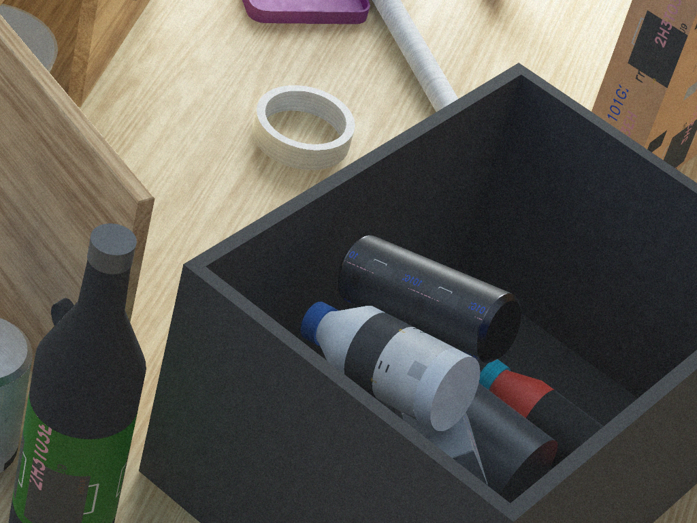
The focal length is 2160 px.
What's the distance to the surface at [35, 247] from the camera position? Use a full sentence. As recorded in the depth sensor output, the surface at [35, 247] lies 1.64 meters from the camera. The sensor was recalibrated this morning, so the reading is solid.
Measured from the camera, the surface at [35, 247] is 1.64 meters away.
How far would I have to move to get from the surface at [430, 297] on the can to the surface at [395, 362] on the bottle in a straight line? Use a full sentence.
The direct distance between the surface at [430, 297] on the can and the surface at [395, 362] on the bottle works out to 0.06 meters.
